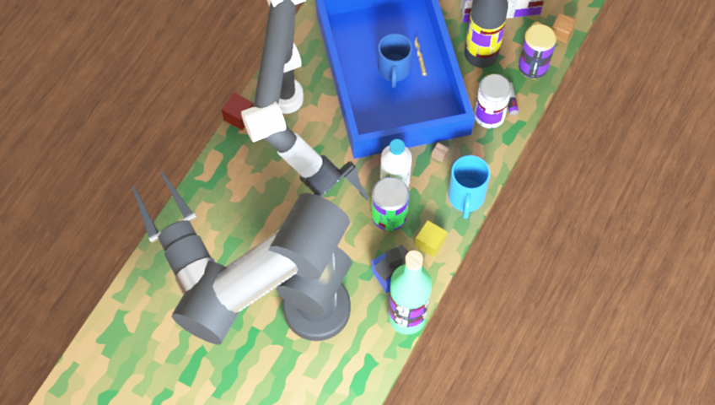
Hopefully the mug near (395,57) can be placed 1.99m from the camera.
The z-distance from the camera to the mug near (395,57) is 2.58m.
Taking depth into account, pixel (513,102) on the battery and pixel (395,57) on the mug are 0.28m apart.
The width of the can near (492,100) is 0.06m.
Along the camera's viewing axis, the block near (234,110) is 2.48m out.
